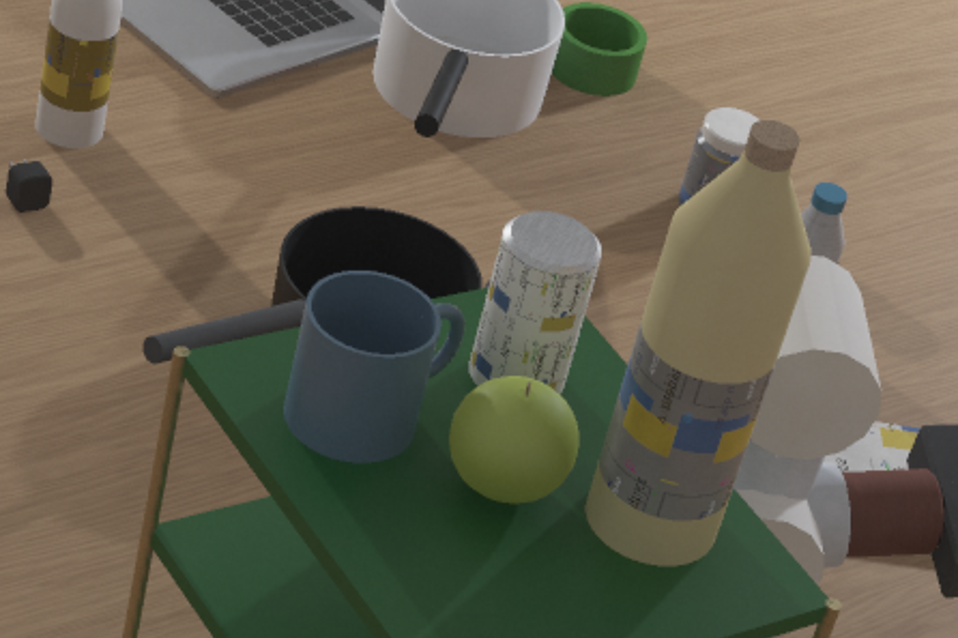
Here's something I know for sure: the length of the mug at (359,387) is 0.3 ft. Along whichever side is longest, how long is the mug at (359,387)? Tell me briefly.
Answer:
The overall length of the mug at (359,387) works out to 0.3 ft.
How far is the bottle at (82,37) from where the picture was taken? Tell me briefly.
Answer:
The range from the camera to the bottle at (82,37) is 6.3 ft.
